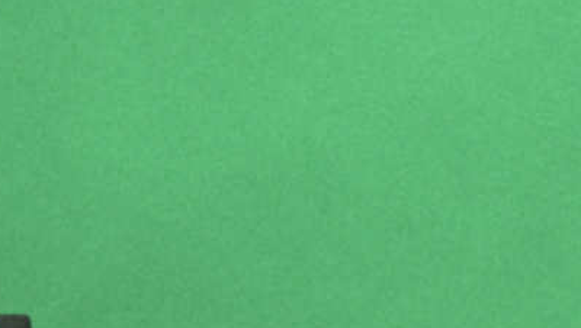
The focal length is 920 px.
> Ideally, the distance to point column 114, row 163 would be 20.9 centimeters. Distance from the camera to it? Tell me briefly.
Looks like 23.8 centimeters.
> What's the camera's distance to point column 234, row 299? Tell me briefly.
24.8 centimeters.
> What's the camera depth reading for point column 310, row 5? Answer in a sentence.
The camera is 21.6 centimeters from point column 310, row 5.
